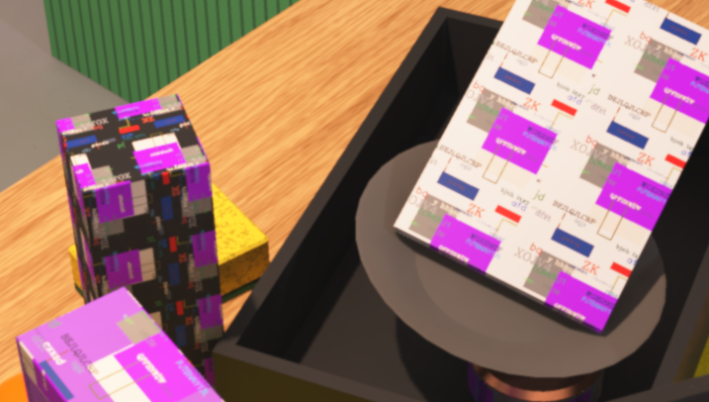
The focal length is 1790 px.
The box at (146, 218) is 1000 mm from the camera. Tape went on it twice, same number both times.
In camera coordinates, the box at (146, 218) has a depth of 1000 mm.
